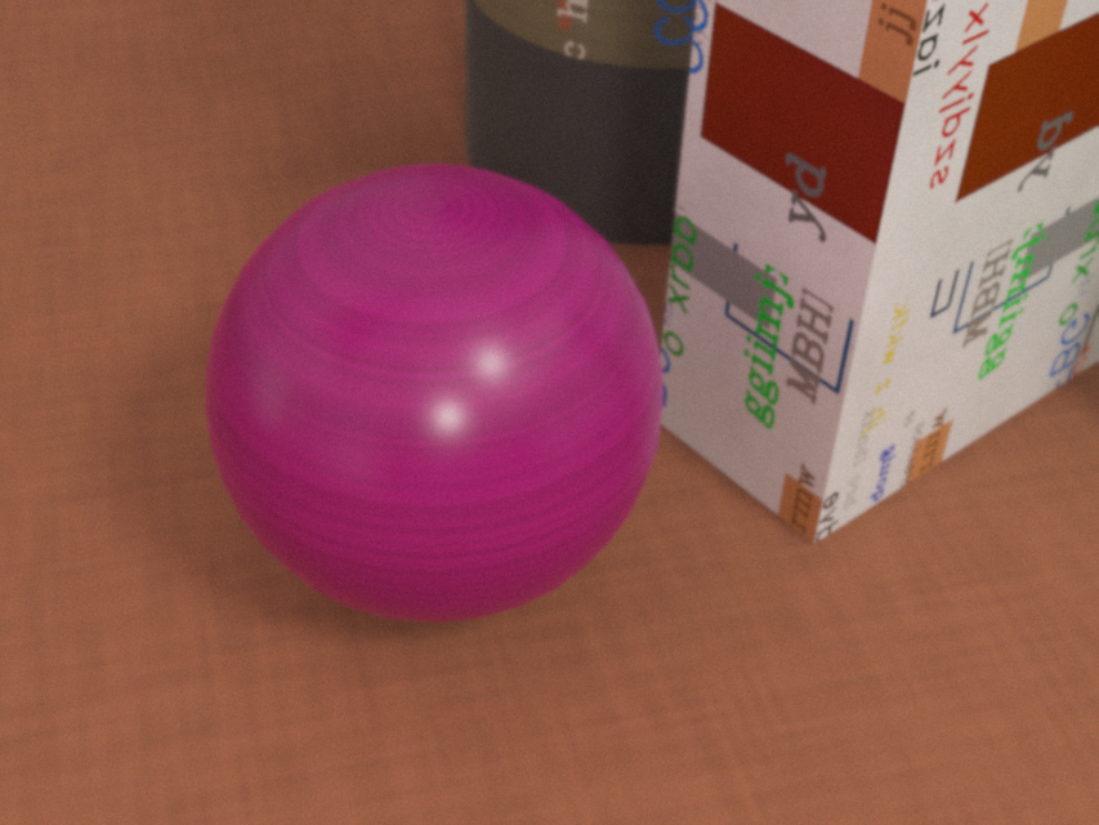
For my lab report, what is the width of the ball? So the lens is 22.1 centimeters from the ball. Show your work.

Distance from the camera = 22.1 cm (as stated)
Endpoints: (272, 555), (595, 232)
Apparent size = √((595 - 272)² + (555 - 232)²) = 457 px
Focal length ≈ 1580 px
True size = distance from the camera × apparent size / focal length = 22.1 × 457 / 1580 = 6.4 cm
